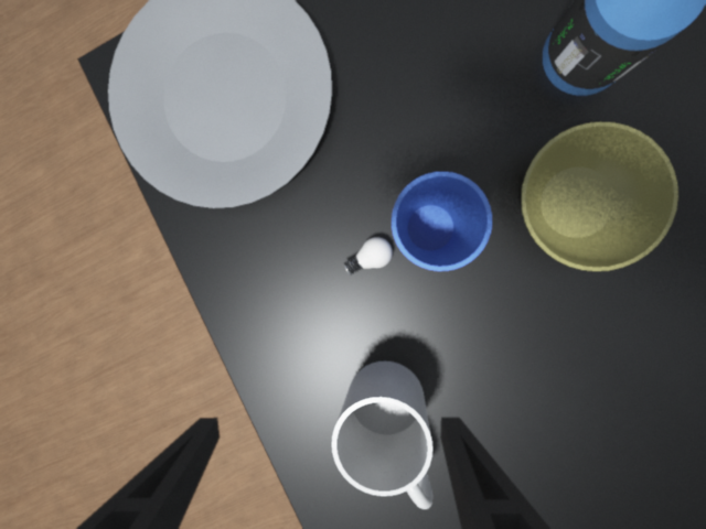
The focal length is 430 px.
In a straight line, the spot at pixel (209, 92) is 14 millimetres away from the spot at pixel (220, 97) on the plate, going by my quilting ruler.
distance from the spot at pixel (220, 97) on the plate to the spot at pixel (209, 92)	14 millimetres.
